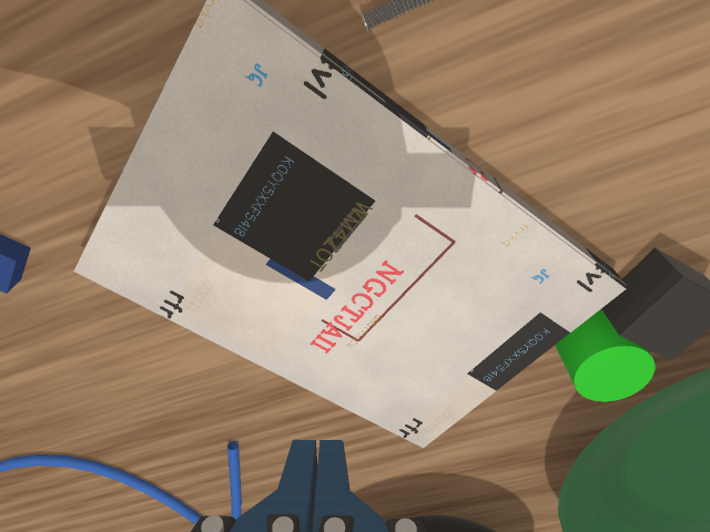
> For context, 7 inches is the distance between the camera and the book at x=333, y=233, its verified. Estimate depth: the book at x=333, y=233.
7 inches
